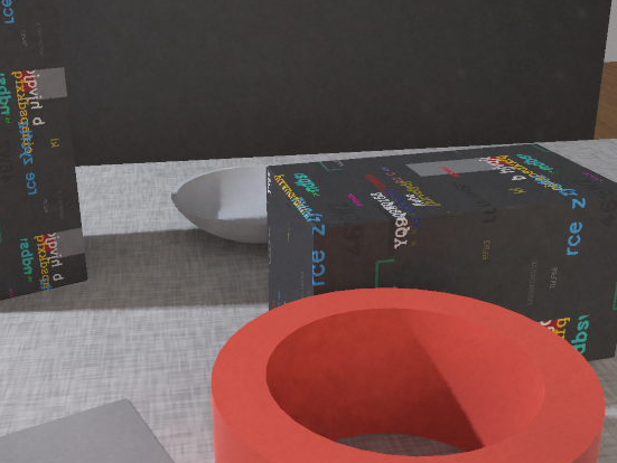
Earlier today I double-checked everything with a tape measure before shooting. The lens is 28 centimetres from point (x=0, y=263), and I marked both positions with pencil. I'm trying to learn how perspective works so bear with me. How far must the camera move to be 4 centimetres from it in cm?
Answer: 24 centimetres.
